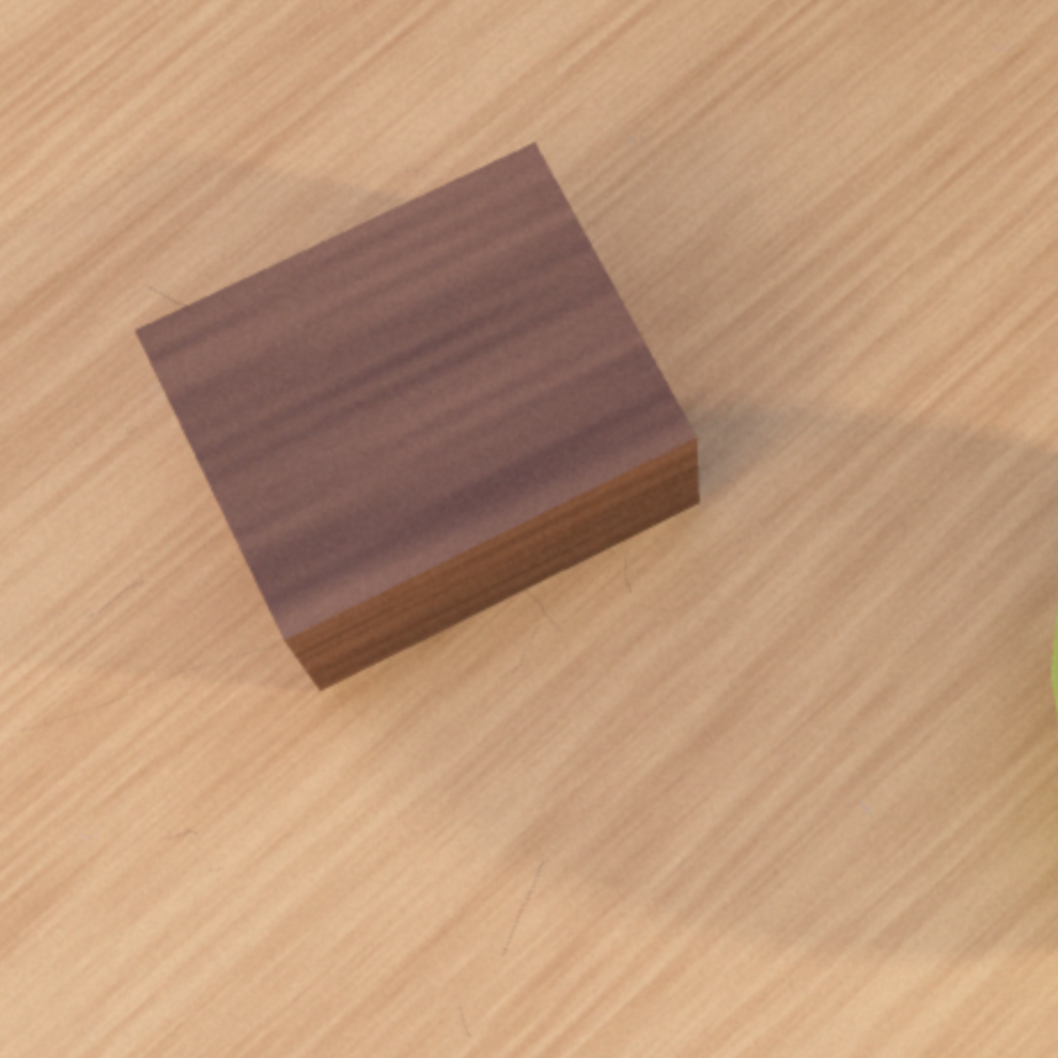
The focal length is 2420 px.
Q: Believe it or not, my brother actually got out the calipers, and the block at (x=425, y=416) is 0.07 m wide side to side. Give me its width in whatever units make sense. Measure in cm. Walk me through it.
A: Physical size = 7.0 cm (given)
Answer: 7.0 cm
